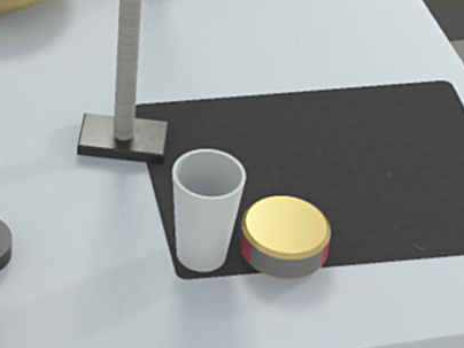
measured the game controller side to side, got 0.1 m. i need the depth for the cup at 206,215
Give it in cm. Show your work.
Physical size ≈ 5.8 cm
Edge pixels: (175, 210), (237, 210)
Apparent size = 237 − 175 = 62 px
Focal length ≈ 1570 px
Depth = focal length × physical size ÷ apparent size = 1570 × 5.8 ÷ 62 = 146.9 cm
